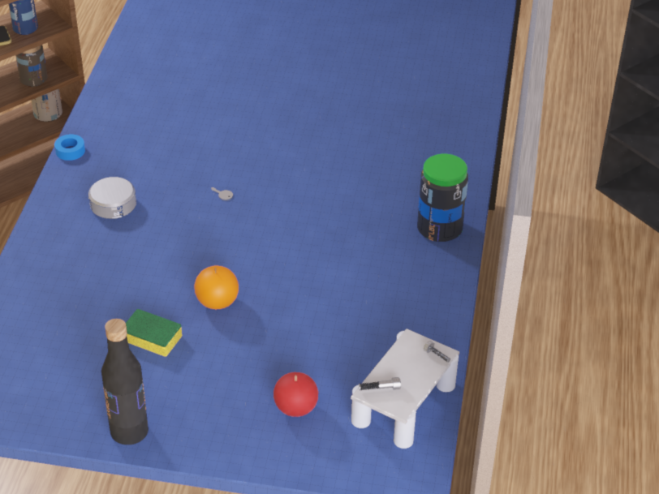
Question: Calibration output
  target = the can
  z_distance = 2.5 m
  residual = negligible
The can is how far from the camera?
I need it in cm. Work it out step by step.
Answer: Distance ~ 250.0 cm (as stated)
No estimate is needed, so the answer is 250.0 cm.
